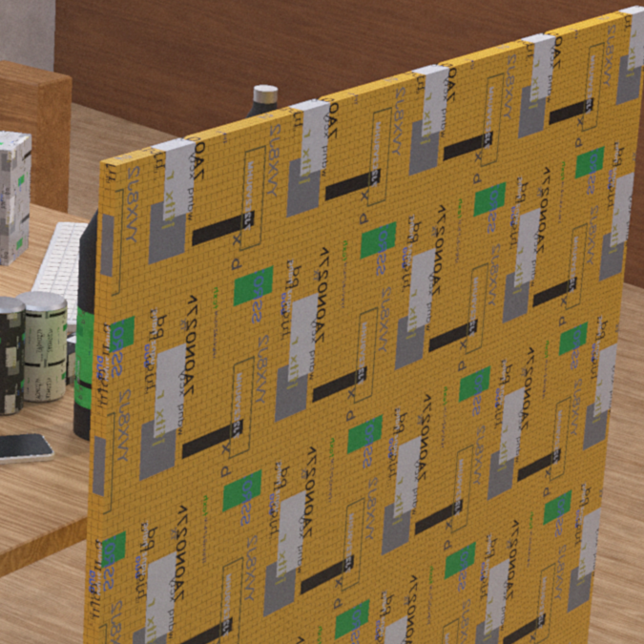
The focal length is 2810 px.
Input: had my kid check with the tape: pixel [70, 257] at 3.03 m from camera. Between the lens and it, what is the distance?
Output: 3.03 m
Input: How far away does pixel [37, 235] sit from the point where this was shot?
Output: About 3.14 m
